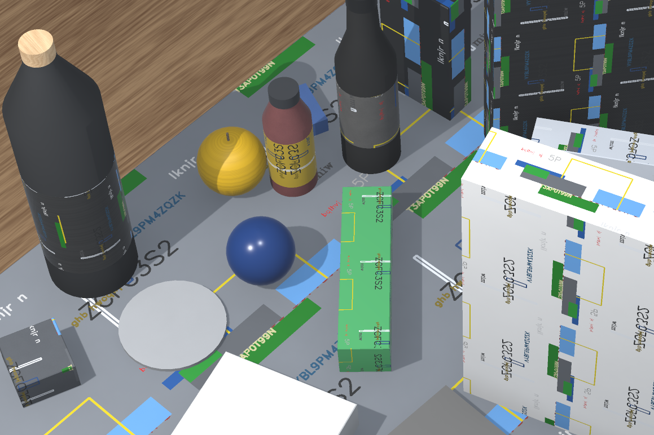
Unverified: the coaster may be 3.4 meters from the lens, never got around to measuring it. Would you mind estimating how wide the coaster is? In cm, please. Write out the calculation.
Depth ≈ 180.2 cm
Edge pixels: (118, 325), (226, 325)
Span in the image = 226 − 118 = 108 px
Focal length ≈ 1900 px
True span = depth × span in the image ÷ focal length = 180.2 × 108 ÷ 1900 = 10.2 cm
